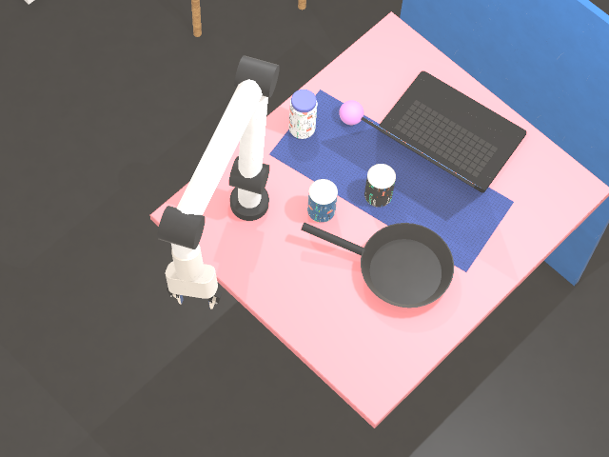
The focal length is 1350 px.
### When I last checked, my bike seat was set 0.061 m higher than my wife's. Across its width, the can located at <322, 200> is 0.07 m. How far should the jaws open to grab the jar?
0.07 m

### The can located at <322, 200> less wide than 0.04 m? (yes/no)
no

